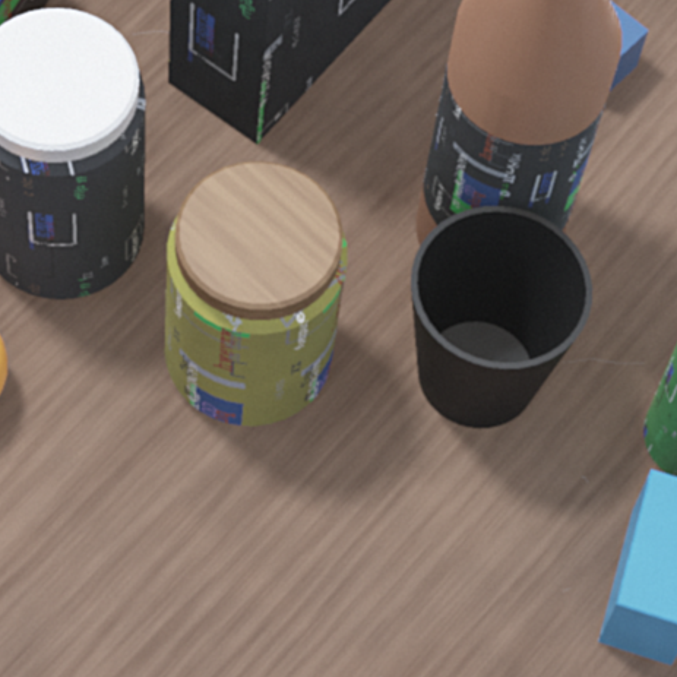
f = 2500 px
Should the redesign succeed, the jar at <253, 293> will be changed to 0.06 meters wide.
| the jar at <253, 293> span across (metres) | 0.08 |
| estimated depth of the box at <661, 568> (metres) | 1.143 |
